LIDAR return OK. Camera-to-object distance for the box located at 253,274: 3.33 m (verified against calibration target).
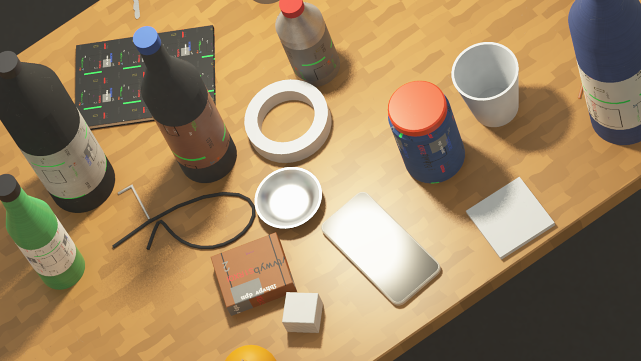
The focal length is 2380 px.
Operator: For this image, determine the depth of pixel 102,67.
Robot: About 3.57 m.
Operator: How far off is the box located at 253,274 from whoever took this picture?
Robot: 3.33 m.
